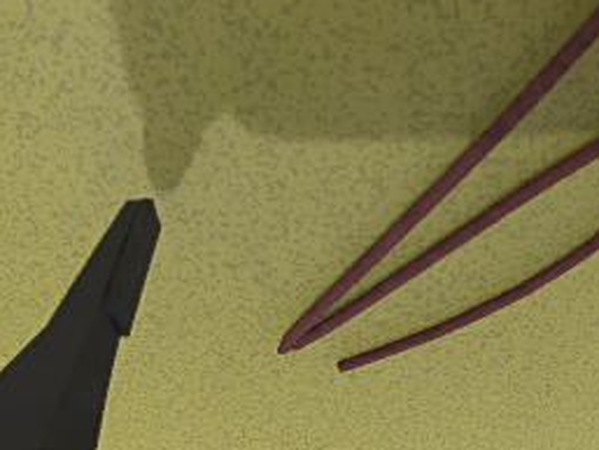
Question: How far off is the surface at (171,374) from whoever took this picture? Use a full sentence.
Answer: The depth of the surface at (171,374) is 15.9 centimeters.

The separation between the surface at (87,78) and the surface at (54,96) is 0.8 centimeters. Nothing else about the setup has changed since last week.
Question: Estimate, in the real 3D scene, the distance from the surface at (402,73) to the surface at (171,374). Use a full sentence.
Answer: A straight line from the surface at (402,73) to the surface at (171,374) would be 10.9 centimeters long.

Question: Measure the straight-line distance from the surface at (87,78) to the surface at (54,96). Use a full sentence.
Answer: From the surface at (87,78) to the surface at (54,96) it is 0.8 centimeters.

